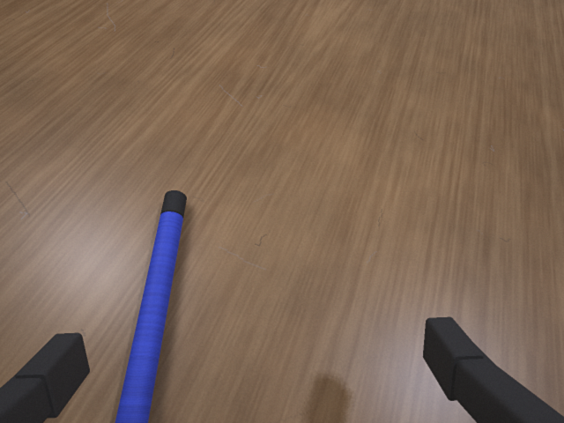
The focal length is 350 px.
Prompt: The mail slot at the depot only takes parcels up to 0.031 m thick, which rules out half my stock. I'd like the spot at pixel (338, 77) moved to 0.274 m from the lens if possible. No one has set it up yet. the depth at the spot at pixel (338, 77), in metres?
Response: 0.271 m

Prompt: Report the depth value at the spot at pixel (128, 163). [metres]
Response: 0.21 m

